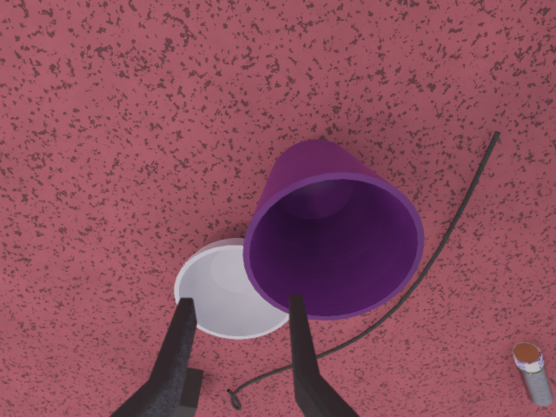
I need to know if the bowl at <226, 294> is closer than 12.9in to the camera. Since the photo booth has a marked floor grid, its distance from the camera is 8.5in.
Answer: Yes
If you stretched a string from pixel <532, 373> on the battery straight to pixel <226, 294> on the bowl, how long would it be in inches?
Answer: 8.5in
